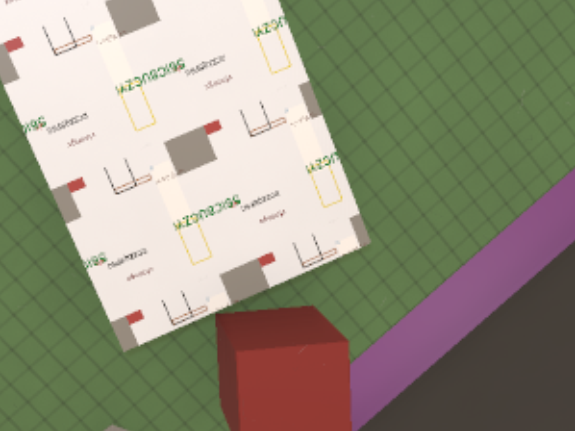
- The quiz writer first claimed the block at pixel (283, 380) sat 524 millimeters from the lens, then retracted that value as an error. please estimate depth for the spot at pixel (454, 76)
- 460 millimeters
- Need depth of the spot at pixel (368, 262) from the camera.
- 464 millimeters
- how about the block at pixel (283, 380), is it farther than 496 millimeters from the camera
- No
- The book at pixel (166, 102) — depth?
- 413 millimeters
